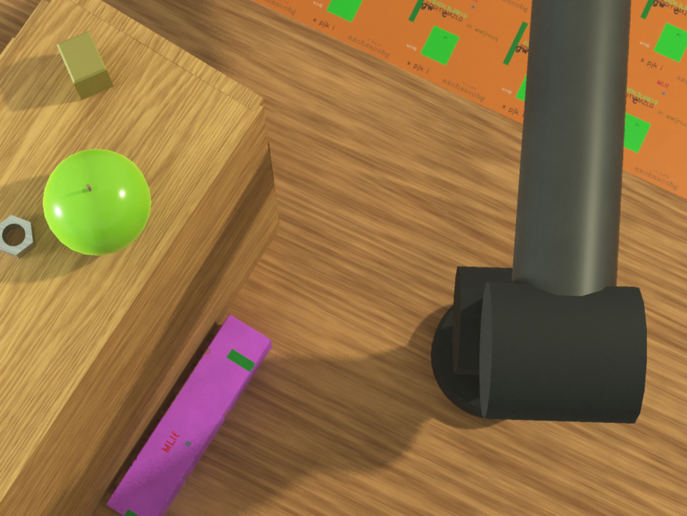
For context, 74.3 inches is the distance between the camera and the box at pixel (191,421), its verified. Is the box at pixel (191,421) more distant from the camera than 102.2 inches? no
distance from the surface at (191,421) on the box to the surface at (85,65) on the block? It comes to 22.1 inches.
